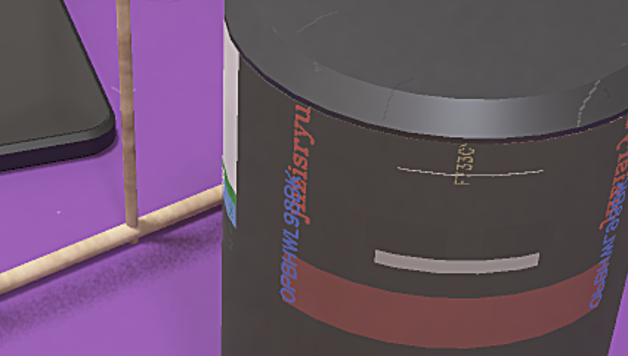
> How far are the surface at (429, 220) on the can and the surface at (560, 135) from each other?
roughly 2.3 cm
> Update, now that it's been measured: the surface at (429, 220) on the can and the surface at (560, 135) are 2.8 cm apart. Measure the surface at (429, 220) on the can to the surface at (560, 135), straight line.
2.8 cm
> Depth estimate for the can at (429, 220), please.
roughly 26.4 cm
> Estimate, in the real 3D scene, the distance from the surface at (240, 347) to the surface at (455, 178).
roughly 8 cm
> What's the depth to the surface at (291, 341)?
roughly 29.6 cm
